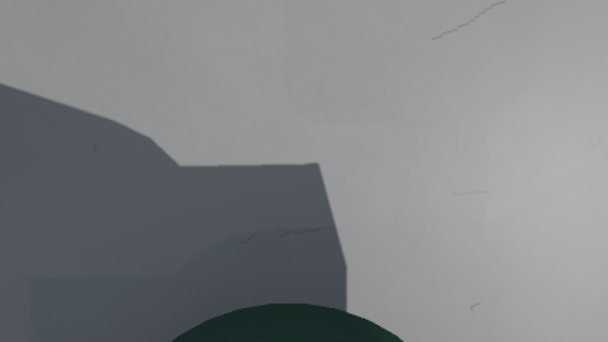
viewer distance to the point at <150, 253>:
16.4 cm
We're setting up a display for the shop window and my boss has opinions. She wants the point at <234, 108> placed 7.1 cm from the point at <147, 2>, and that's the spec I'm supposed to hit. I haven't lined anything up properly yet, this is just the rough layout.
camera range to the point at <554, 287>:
17 cm
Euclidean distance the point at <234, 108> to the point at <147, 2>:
3 cm
